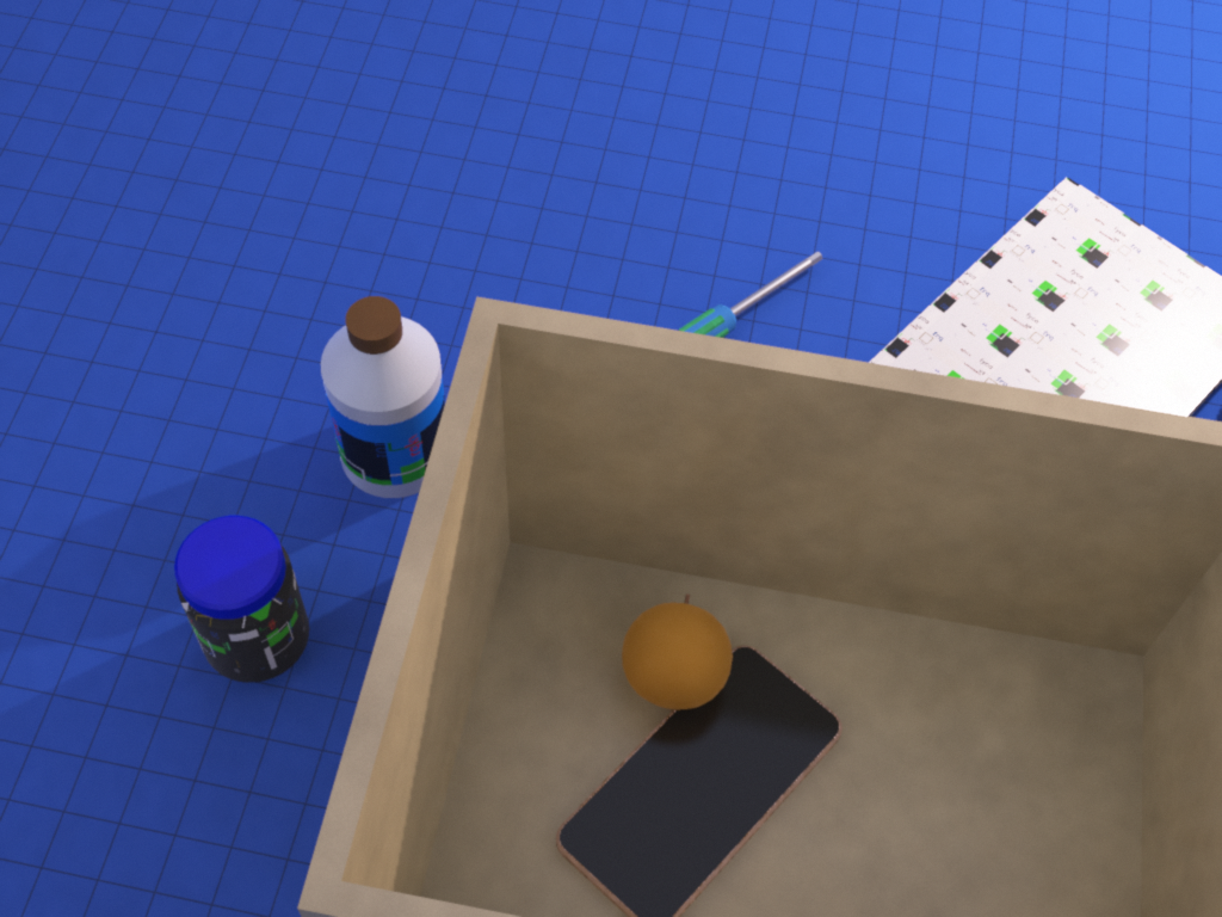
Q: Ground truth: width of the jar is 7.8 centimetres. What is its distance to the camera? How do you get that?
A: True size = 7.8 cm (from the question)
Edges: (188, 616), (296, 580)
Size in pixels = sqrt((296 - 188)^2 + (616 - 580)^2) = 114 px
Focal length ≈ 1580 px
Depth = focal length * true size / size in pixels = 1580 * 7.8 / 114 = 108.1 cm
